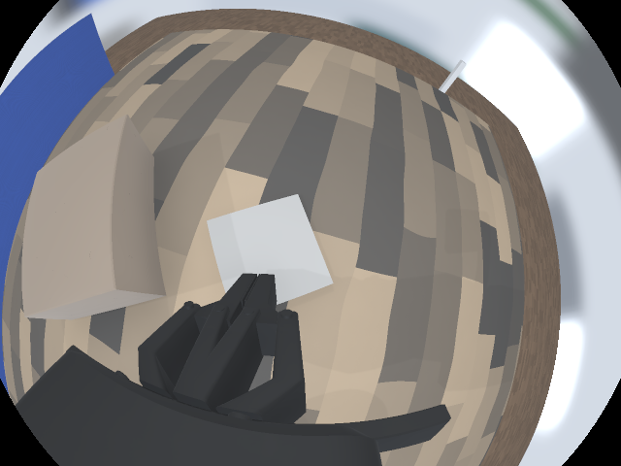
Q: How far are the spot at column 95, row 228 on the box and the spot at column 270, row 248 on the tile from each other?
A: 108 millimetres
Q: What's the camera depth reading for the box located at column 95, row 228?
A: 69 millimetres
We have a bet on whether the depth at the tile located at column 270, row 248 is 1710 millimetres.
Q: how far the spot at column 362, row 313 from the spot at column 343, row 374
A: 45 millimetres
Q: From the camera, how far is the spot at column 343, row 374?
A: 121 millimetres
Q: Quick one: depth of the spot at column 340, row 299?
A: 138 millimetres
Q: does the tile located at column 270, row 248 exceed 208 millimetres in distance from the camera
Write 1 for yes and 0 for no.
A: 0
